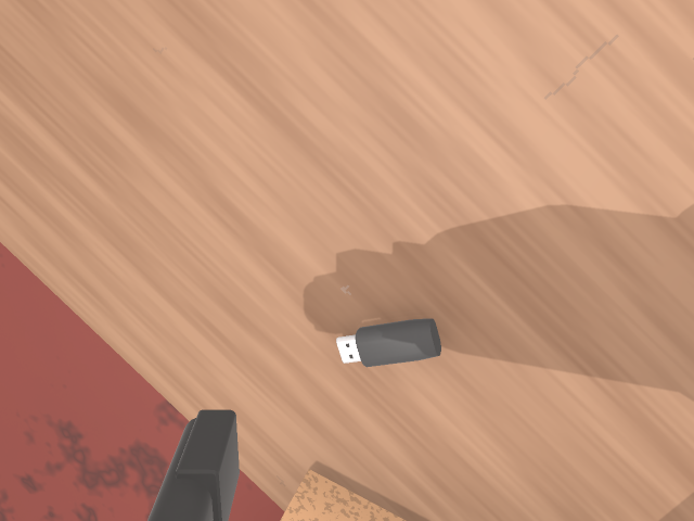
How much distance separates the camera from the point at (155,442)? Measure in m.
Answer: ~0.229 metres
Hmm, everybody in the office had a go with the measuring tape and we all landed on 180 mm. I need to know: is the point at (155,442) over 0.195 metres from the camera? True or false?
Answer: false
